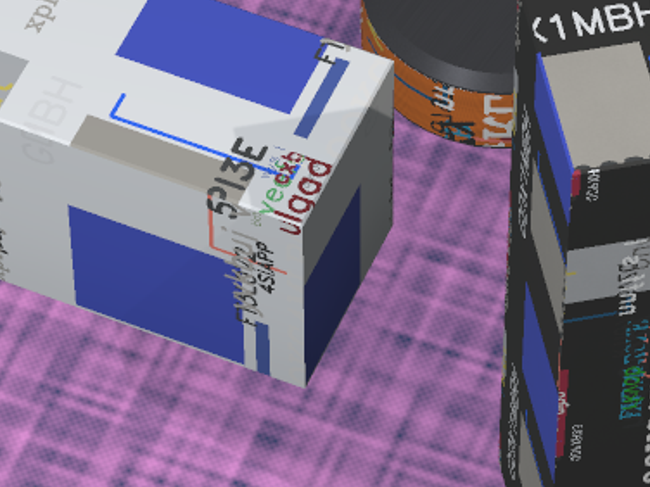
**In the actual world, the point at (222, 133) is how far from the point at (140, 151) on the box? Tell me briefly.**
Roughly 0.02 m in a straight line.

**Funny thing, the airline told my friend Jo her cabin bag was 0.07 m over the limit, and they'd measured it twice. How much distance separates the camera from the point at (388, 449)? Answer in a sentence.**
The camera is 1.36 m from the point at (388, 449).

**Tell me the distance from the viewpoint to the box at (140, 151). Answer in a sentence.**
I'd say 1.32 m.

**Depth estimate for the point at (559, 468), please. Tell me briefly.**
1.25 m from the camera.

